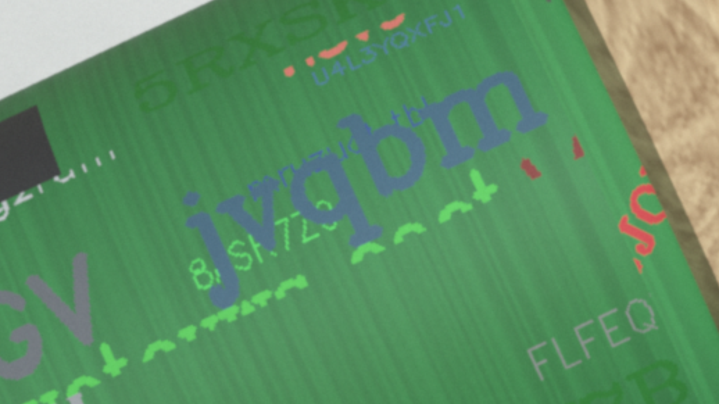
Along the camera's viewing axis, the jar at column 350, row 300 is 59 cm out.
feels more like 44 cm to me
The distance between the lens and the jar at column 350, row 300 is 59 cm.
